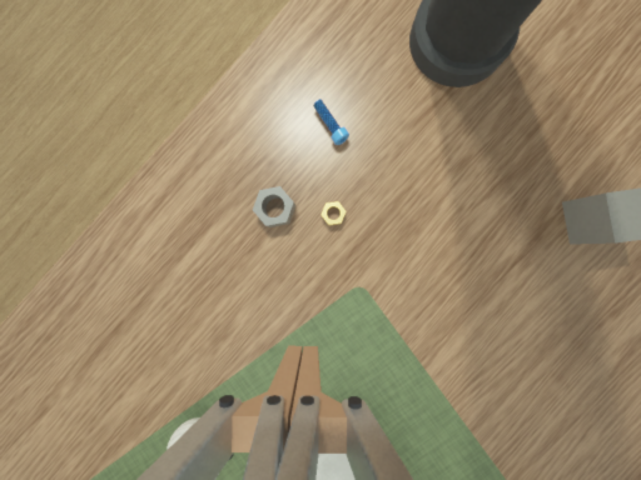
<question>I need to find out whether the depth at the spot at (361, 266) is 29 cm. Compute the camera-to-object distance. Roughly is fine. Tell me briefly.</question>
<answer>About 25 cm from the camera.</answer>
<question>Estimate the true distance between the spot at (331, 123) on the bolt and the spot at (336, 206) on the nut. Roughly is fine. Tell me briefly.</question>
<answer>The distance is about 8 cm.</answer>
